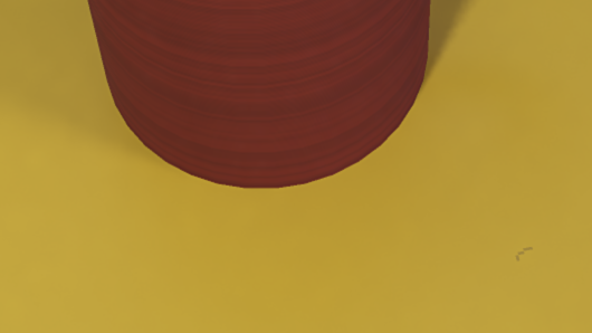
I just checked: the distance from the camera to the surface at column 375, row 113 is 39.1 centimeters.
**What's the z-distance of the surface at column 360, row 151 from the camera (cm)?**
40 centimeters

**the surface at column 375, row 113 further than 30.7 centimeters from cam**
yes

